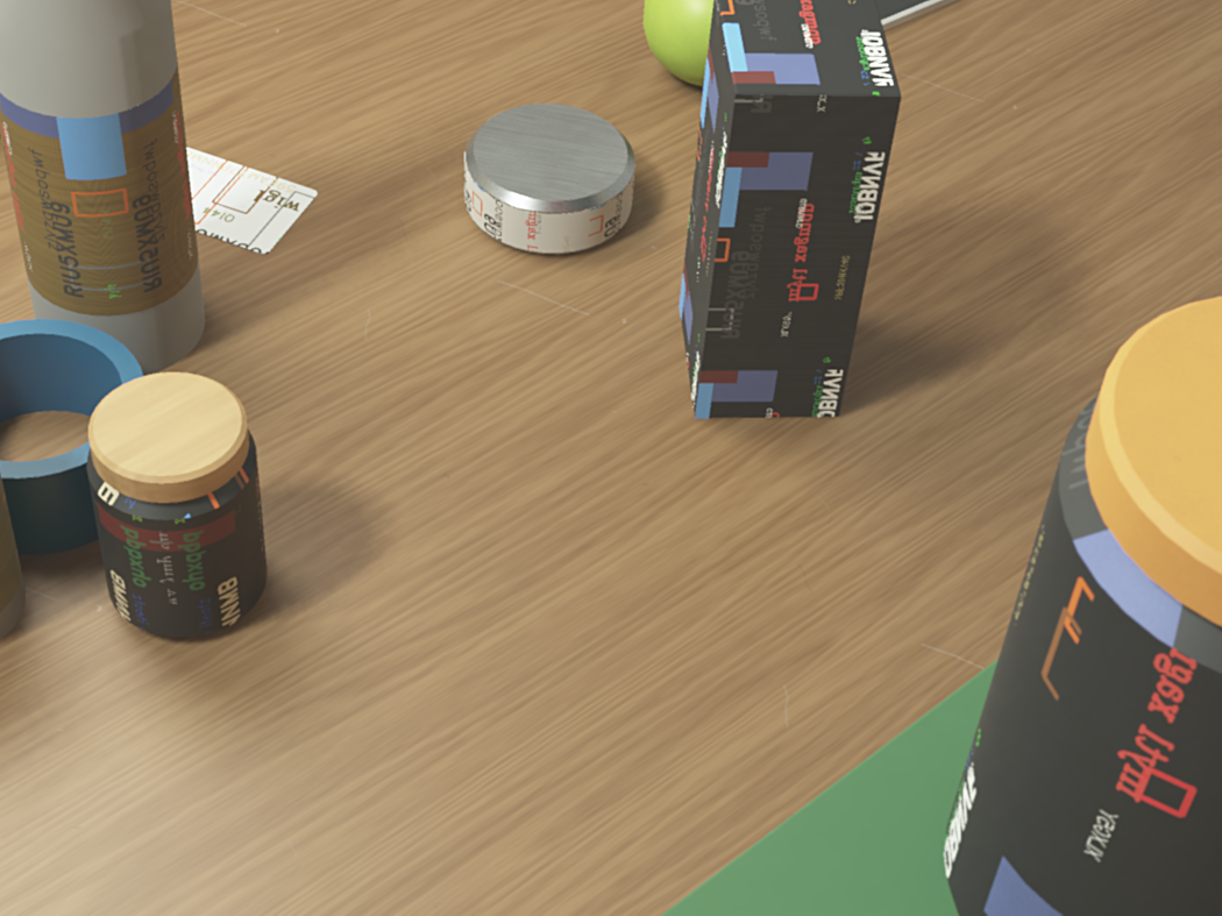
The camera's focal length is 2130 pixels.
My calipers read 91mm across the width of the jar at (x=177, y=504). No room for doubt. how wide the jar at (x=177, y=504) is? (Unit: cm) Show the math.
Actual span ≈ 9.1 cm (given)
There's nothing to calculate: the width is 9.1 cm.
